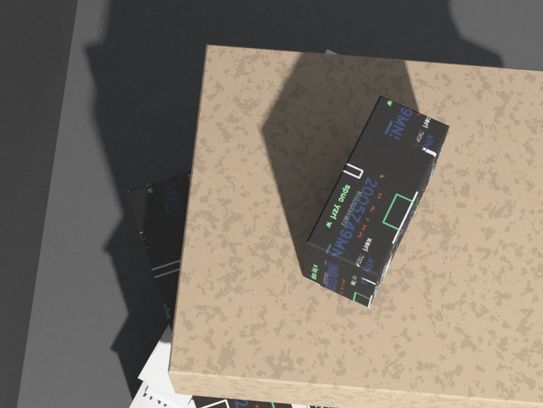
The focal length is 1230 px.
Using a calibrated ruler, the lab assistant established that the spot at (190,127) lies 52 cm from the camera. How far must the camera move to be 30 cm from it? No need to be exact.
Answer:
22 cm
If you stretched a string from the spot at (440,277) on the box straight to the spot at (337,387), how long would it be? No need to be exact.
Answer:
approx. 5 cm
